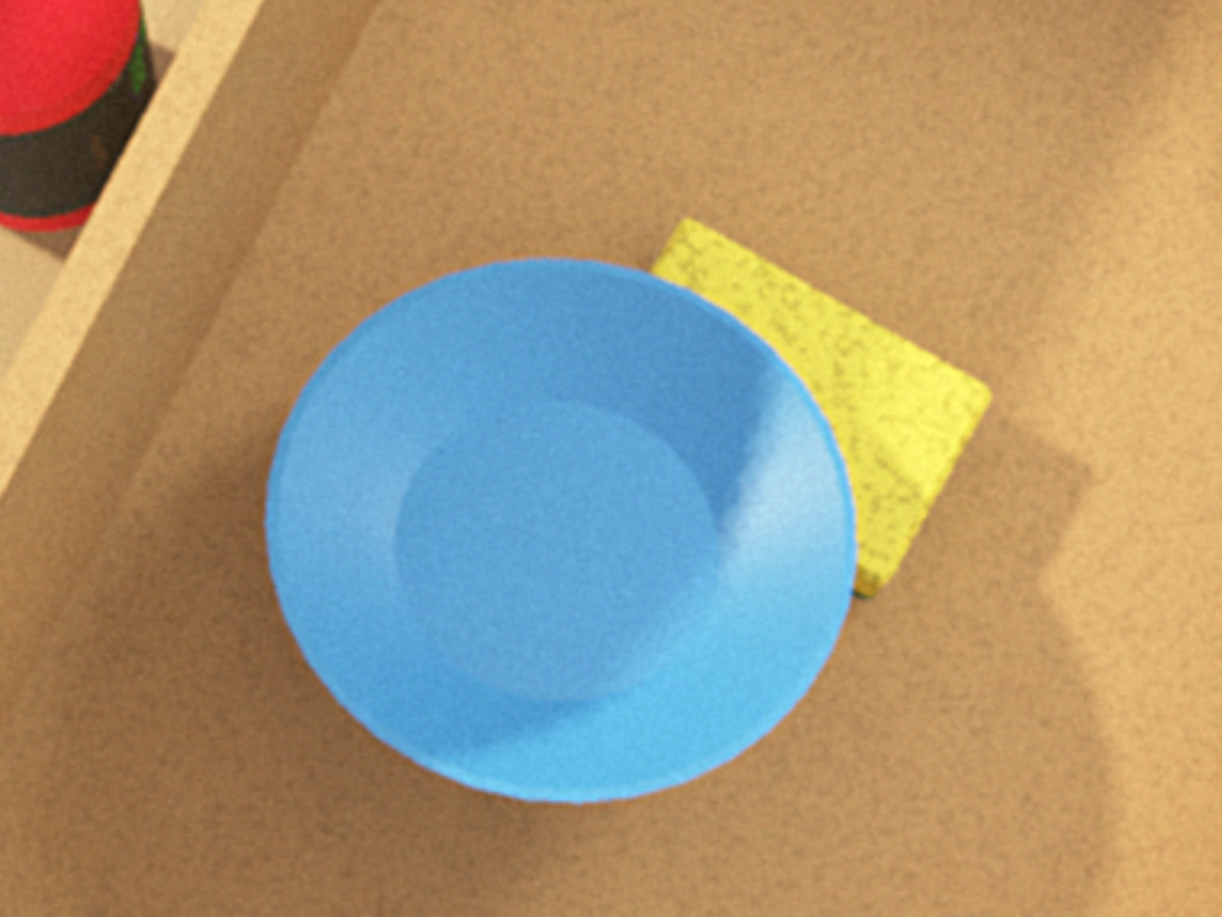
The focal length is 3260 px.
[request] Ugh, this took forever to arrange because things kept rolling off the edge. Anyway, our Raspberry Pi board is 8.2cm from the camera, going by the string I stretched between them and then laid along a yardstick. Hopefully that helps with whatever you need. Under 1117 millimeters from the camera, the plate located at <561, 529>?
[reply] yes
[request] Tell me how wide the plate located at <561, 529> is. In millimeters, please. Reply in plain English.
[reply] It measures about 151 millimeters.
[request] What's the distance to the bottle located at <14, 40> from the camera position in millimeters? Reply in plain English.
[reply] It's 814 millimeters away.
